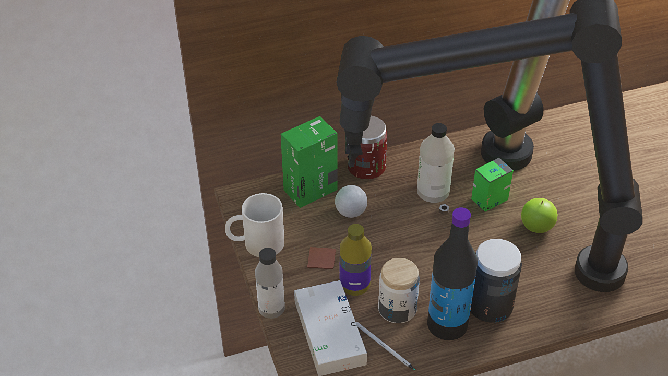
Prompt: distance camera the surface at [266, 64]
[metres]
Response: approx. 2.1 m

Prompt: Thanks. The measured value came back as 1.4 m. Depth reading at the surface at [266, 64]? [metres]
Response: 1.4 m

